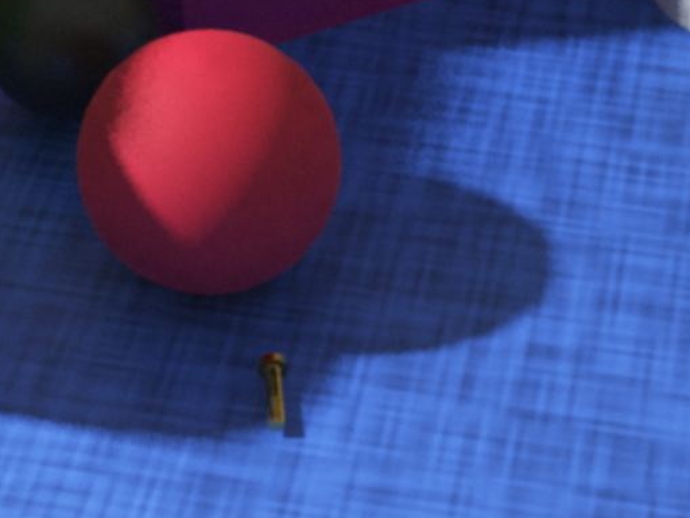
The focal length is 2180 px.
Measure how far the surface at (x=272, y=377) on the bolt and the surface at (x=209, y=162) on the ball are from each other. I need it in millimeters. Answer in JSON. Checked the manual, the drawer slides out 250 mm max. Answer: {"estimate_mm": 57}
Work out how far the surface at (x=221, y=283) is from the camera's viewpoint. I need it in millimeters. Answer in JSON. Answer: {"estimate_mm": 540}
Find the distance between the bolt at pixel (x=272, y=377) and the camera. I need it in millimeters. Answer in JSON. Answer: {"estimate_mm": 536}
